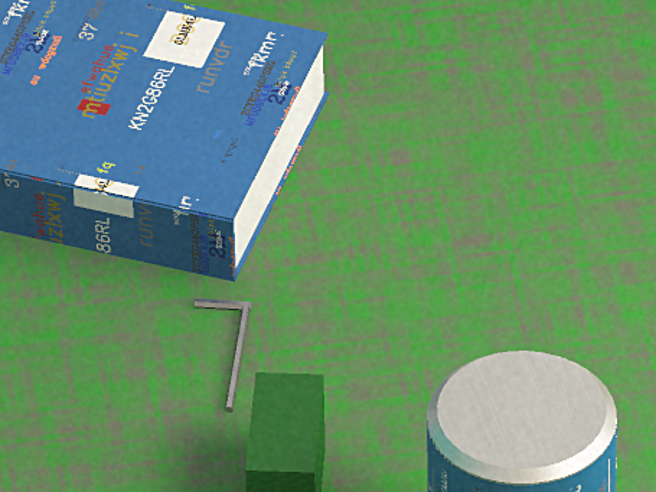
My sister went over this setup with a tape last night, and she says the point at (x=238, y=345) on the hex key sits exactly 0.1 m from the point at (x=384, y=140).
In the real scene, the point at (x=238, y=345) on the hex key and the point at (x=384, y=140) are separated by 0.1 m, point to point.
